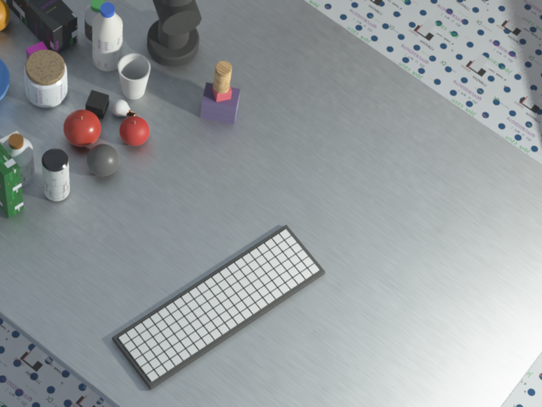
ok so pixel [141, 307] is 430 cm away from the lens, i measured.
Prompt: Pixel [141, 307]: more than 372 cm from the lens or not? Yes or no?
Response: Yes.

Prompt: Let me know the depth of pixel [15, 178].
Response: That's 422 cm.

